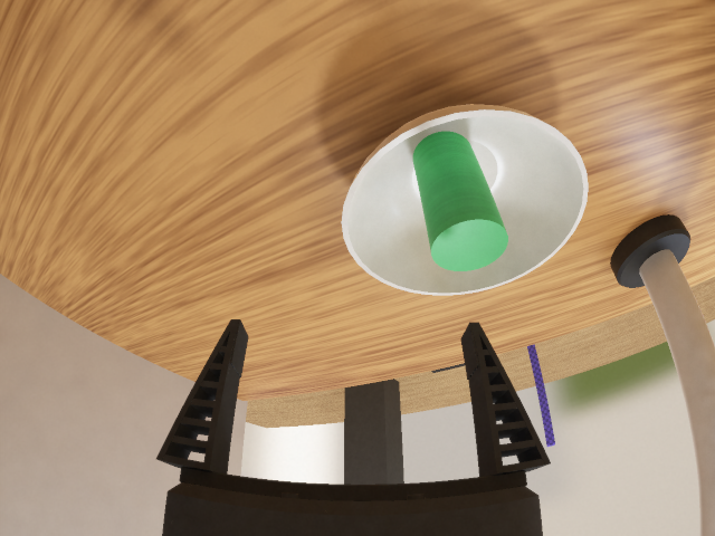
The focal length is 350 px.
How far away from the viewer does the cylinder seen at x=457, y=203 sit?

13.9 centimeters.

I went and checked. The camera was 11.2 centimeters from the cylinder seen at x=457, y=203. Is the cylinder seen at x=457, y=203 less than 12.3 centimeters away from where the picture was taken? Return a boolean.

True

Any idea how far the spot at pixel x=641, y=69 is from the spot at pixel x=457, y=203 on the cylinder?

12.1 centimeters.

